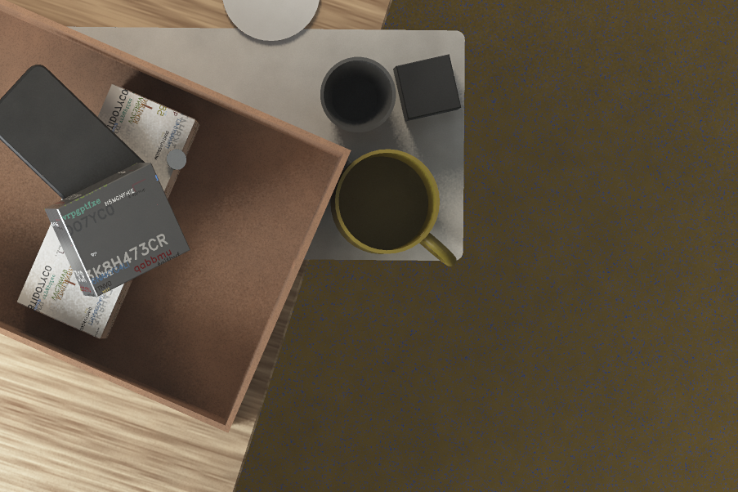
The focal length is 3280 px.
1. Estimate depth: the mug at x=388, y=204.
The distance between the lens and the mug at x=388, y=204 is 9 ft.
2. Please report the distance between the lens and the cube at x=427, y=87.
The cube at x=427, y=87 has a depth from the camera of 9 ft.
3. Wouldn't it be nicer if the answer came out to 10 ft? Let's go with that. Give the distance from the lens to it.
Relative to the camera, the cube at x=427, y=87 sits at a depth of 9 ft.
